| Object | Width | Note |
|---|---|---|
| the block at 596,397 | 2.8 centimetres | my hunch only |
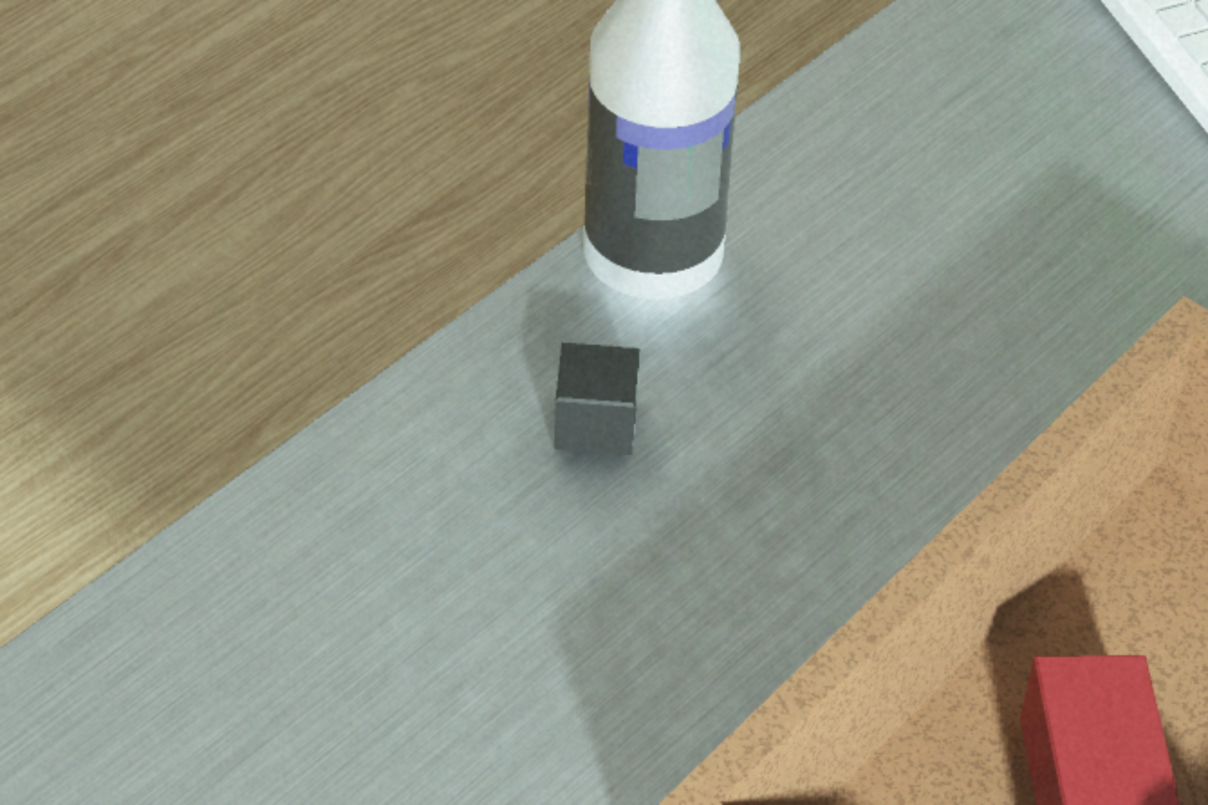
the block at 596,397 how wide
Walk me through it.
Distance ~ 106.9 cm
Edges: (557, 395), (637, 401)
Size in pixels = sqrt((637 - 557)**2 + (401 - 395)**2) = 80 px
Focal length ~ 2810 px
Real size = distance * size in pixels / focal length = 106.9 * 80 / 2810 = 3.0 cm
